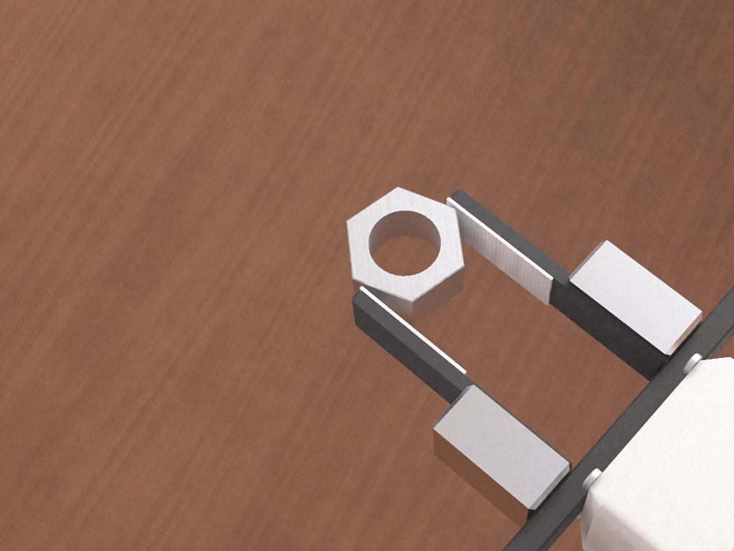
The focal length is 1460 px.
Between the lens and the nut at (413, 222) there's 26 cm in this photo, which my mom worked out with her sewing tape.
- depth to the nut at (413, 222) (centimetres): 26
